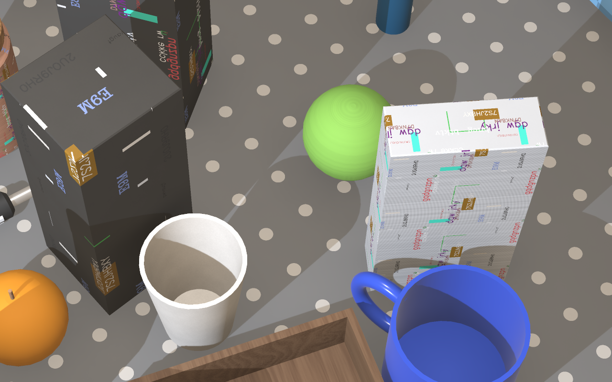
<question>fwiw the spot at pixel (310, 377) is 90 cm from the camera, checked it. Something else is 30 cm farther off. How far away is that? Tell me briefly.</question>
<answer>Going by the figure you gave, it's 120 cm.</answer>
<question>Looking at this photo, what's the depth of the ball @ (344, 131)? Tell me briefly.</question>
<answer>The distance from the camera to the ball @ (344, 131) is 92.7 cm.</answer>
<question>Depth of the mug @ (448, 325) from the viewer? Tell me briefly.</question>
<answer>Seen from the camera, the mug @ (448, 325) lies at a depth of 92 cm.</answer>
